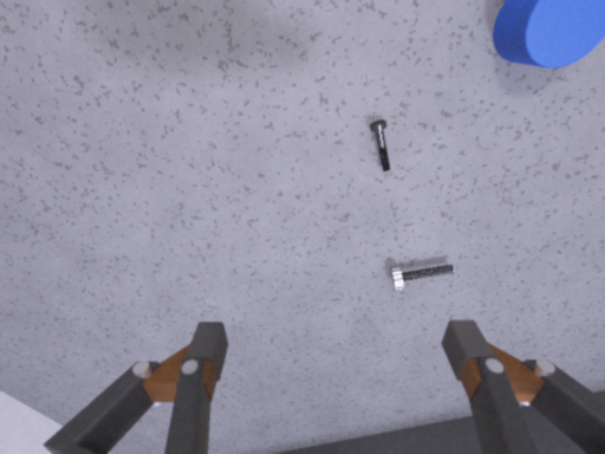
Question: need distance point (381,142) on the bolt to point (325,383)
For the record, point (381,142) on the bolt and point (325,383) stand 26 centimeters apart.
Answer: 26 centimeters

